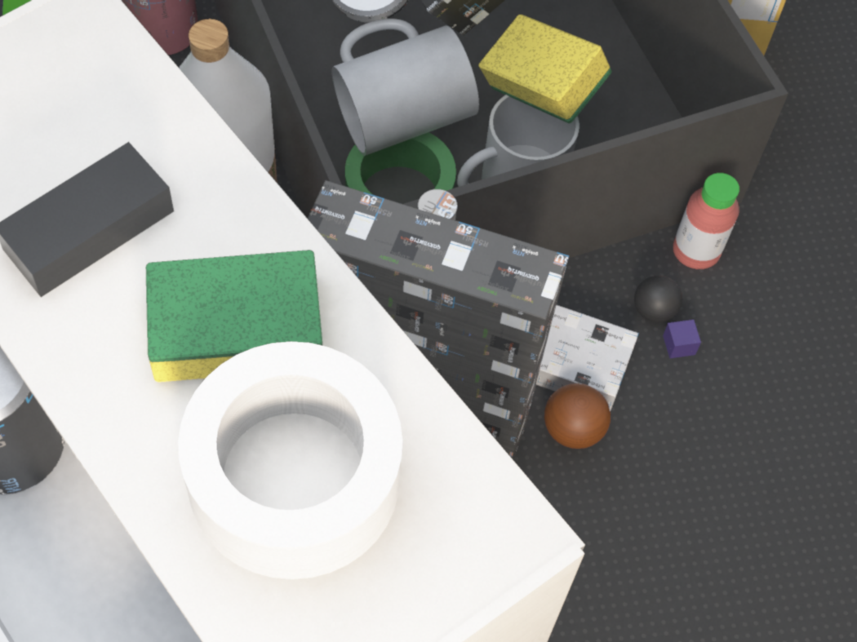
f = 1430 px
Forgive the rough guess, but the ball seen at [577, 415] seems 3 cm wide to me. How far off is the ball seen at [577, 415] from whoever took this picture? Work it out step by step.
Actual size ≈ 5.5 cm
Edges: (544, 416), (610, 416)
Size in the image = 610 − 544 = 66 px
Depth = focal length × actual size ÷ size in the image = 1430 × 5.5 ÷ 66 = 119.2 cm
